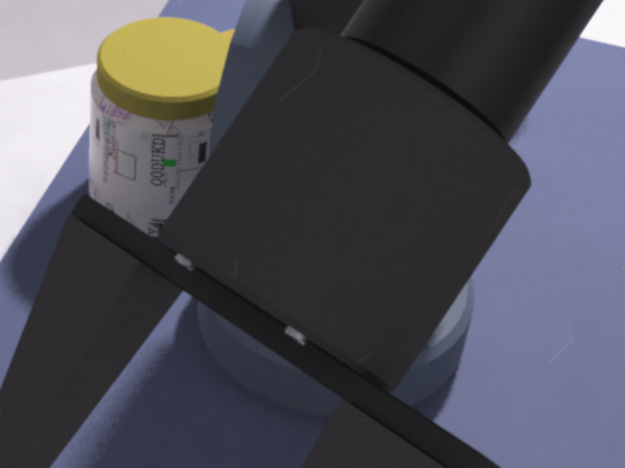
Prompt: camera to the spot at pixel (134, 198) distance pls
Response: 786 mm from the camera.

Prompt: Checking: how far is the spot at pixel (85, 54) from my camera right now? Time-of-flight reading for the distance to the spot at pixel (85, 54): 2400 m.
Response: 2400 m can't be right. It looks like about 2377 mm.

